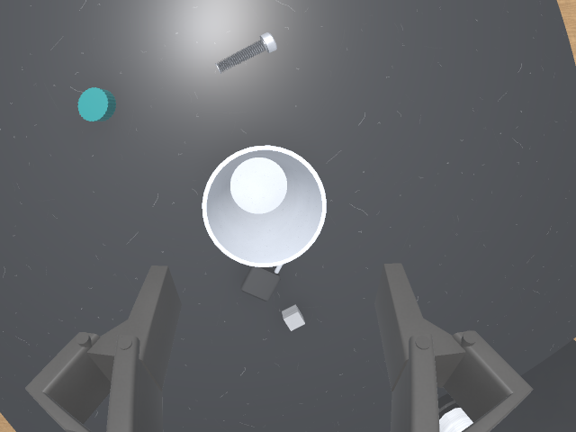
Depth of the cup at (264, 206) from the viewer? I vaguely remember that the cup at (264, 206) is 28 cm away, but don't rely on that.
The cup at (264, 206) sits about 35 cm away.
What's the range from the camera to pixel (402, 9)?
It's roughly 33 cm from the lens.
